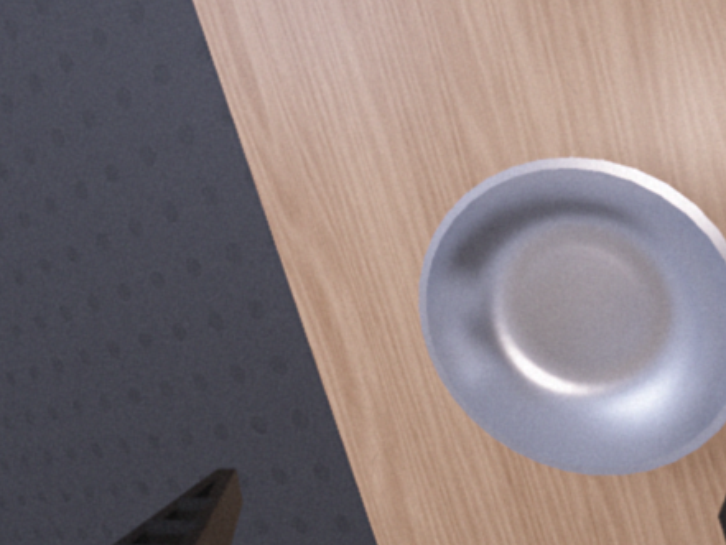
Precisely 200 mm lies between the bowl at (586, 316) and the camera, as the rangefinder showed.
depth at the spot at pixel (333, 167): 244 mm
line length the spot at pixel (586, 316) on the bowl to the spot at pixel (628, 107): 72 mm
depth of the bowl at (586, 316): 200 mm
